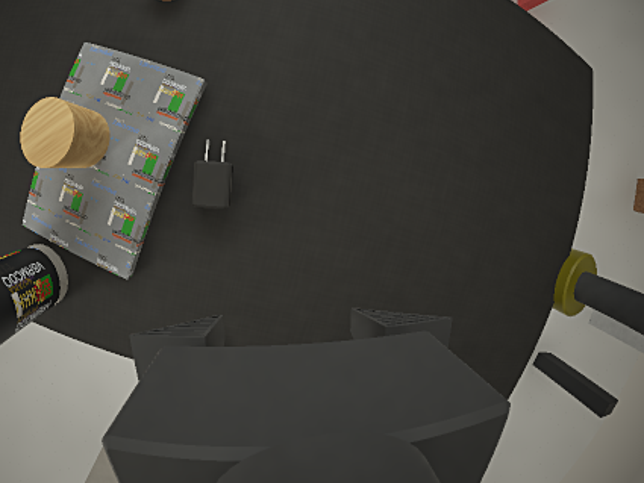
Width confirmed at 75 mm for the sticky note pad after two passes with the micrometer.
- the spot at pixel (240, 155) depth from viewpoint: 252 mm
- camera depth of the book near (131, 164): 221 mm
